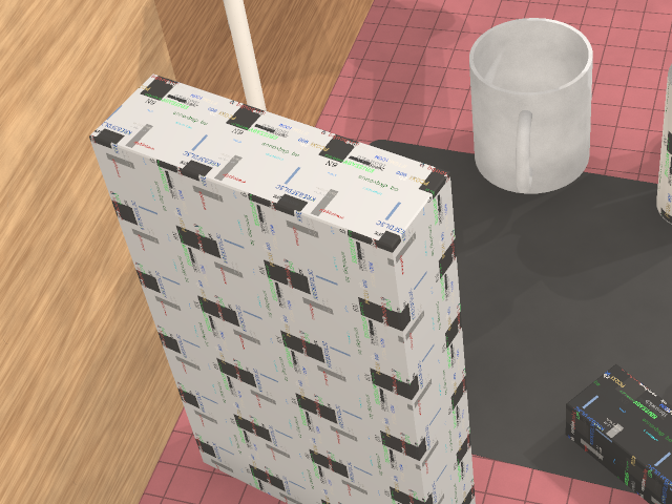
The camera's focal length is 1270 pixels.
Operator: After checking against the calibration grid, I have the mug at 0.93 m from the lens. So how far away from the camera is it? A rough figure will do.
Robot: 0.93 m
